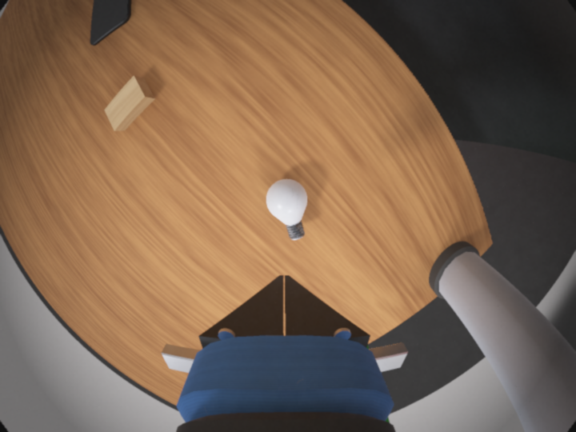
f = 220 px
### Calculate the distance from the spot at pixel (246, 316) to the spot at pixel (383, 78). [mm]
236mm

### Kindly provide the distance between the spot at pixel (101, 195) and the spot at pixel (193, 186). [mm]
157mm

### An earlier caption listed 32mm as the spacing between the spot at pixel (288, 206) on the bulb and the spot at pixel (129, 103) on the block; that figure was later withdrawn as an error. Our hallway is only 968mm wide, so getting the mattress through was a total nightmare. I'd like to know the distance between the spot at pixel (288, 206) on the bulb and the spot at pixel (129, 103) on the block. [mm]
205mm

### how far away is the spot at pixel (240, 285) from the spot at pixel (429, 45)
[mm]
629mm

